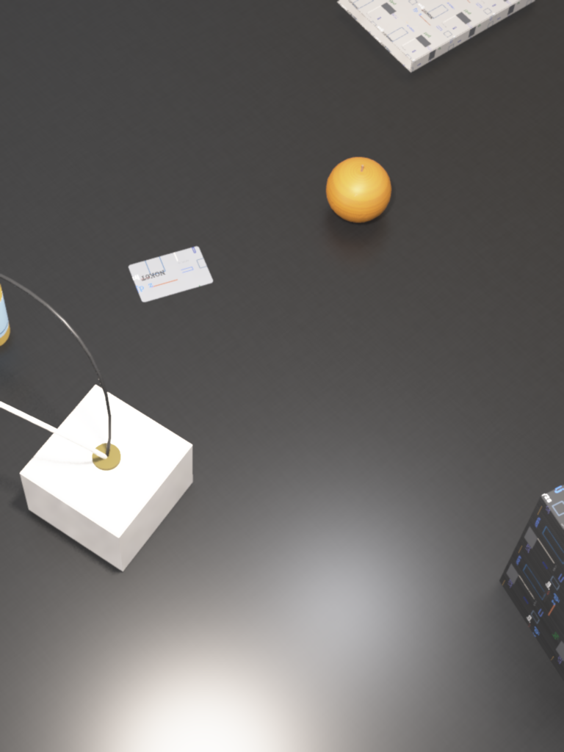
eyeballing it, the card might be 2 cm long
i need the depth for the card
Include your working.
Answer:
Physical size ~ 8.5 cm
Edges: (135, 284), (205, 264)
Size in pixels = sqrt((205 - 135)**2 + (284 - 264)**2) = 73 px
Focal length ~ 1410 px
Distance = focal length * physical size / size in pixels = 1410 * 8.5 / 73 = 164.2 cm
